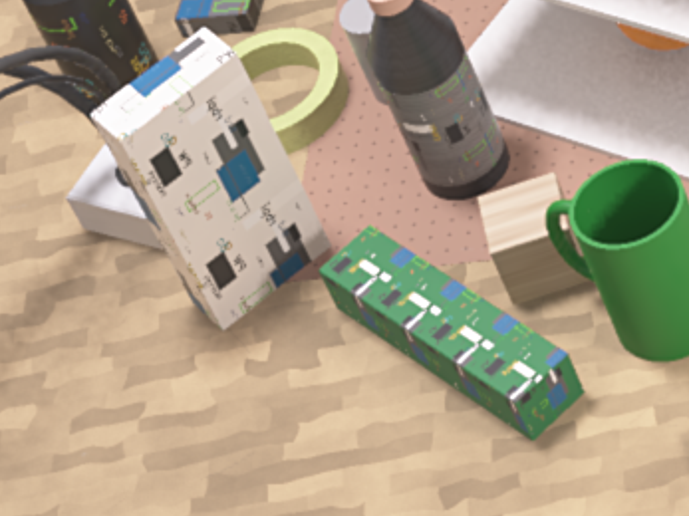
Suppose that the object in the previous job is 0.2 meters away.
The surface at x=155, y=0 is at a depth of 2.6 meters.
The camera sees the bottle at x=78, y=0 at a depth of 2.5 meters.
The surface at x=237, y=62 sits 2.2 meters from the camera.
